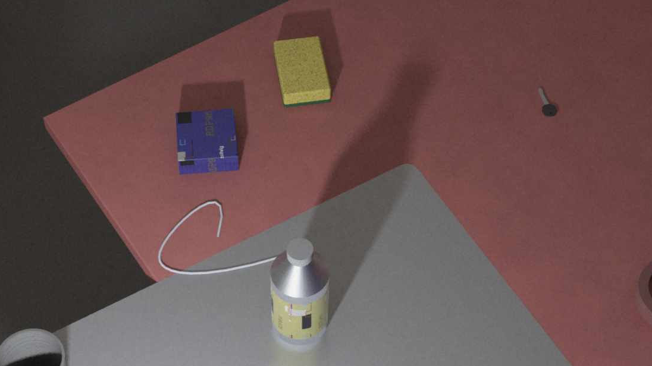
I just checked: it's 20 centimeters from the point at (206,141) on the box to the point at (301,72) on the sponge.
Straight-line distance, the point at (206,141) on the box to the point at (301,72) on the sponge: 20 centimeters.
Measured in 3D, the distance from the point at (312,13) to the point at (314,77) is 17 centimeters.
